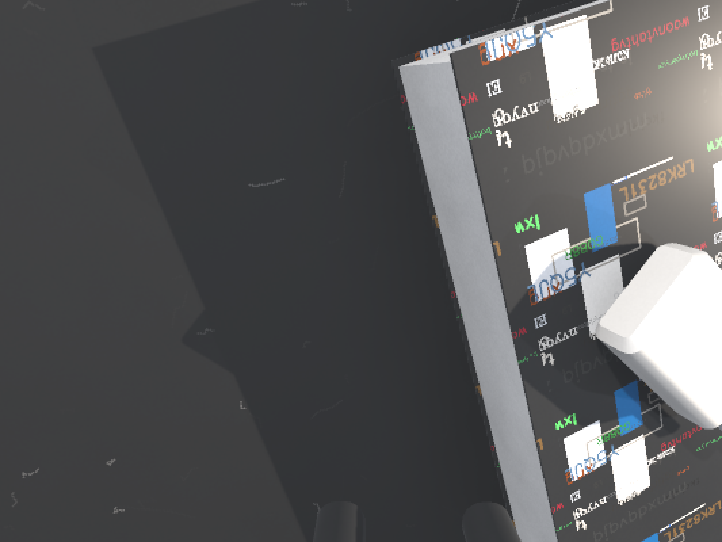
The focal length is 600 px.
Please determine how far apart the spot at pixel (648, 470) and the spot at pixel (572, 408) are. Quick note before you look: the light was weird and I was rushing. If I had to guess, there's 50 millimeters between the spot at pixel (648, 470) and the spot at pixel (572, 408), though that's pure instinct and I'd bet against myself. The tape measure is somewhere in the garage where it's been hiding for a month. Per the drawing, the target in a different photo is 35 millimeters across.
about 42 millimeters
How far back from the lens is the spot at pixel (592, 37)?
about 139 millimeters
